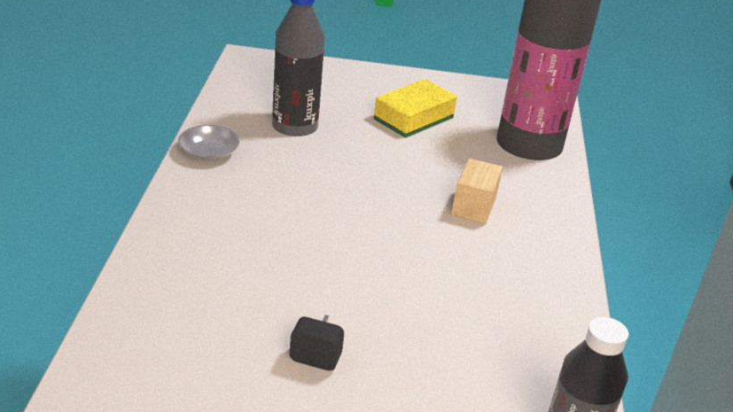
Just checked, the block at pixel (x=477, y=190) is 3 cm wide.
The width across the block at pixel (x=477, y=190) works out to 3 cm.
